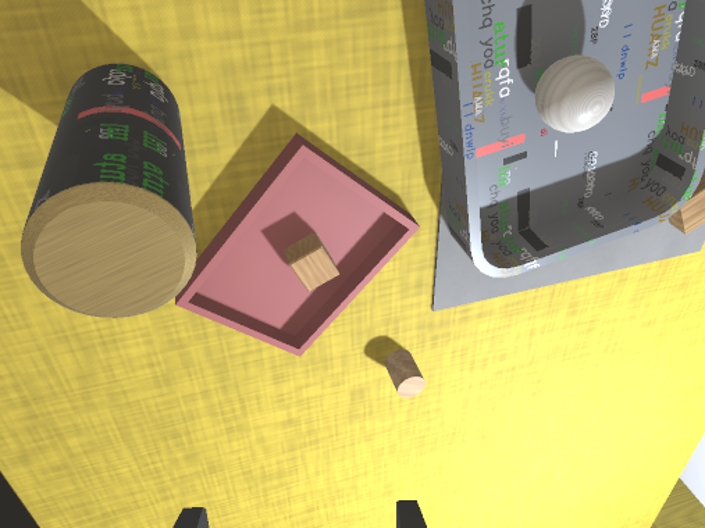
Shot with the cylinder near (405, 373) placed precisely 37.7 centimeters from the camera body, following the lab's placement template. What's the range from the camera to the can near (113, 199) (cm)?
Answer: Roughly 14.9 centimeters
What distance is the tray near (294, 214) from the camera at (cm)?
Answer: Roughly 30.2 centimeters
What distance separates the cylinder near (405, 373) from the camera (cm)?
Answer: 37.7 centimeters
